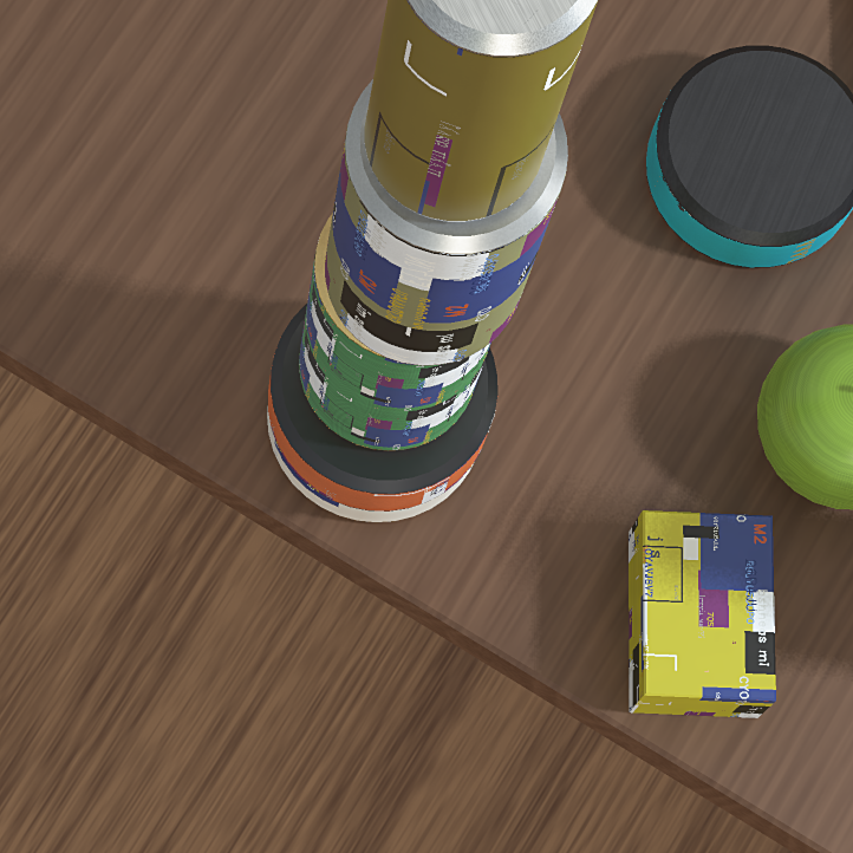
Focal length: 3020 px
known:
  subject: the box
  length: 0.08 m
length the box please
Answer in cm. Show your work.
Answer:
Actual span = 8.0 cm, as given
So the length is 8.0 cm.
